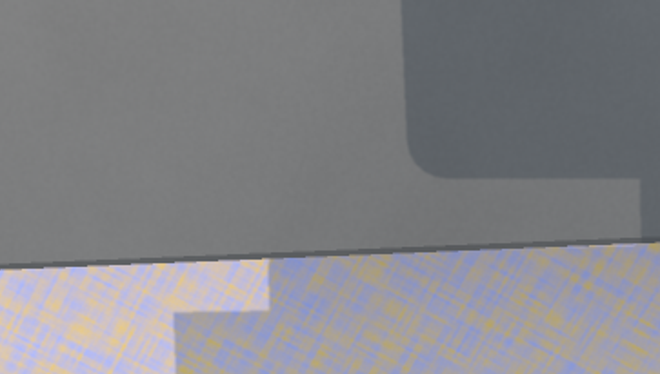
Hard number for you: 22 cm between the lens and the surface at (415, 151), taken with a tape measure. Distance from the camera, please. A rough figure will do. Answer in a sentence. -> No need to estimate: it's 22 cm.
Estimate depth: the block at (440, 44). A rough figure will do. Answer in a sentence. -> The depth is 22 cm.
